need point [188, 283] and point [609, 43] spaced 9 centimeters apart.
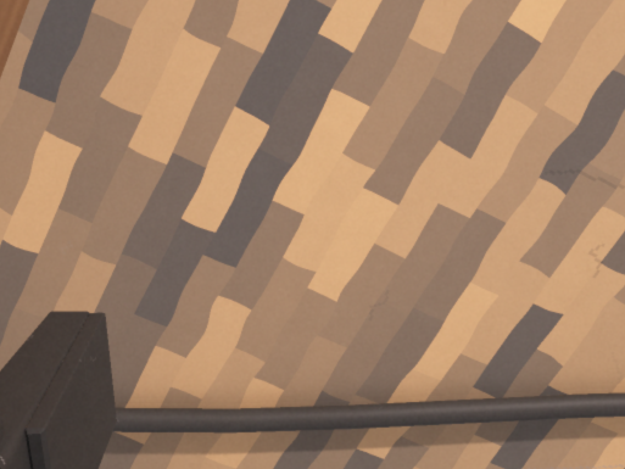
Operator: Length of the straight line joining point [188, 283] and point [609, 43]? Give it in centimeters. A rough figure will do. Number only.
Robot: 10
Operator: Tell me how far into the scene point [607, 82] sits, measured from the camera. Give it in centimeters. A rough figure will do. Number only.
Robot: 16
